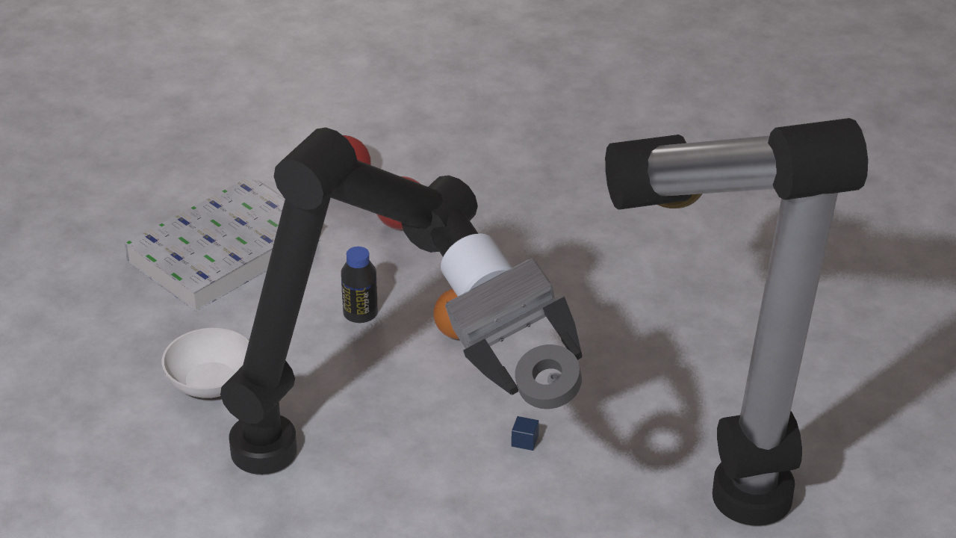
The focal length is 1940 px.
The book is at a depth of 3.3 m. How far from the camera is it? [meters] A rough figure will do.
3.3

